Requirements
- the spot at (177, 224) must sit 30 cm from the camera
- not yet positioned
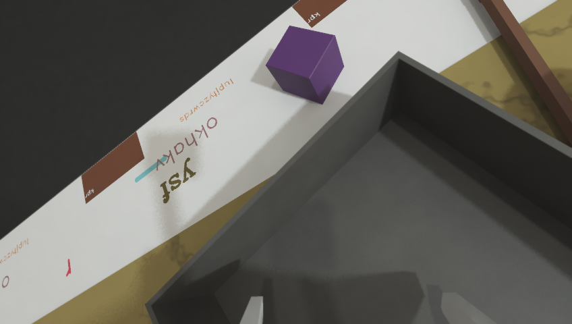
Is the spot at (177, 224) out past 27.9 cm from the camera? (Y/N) N
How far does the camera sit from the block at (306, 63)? About 16.7 cm from the camera.
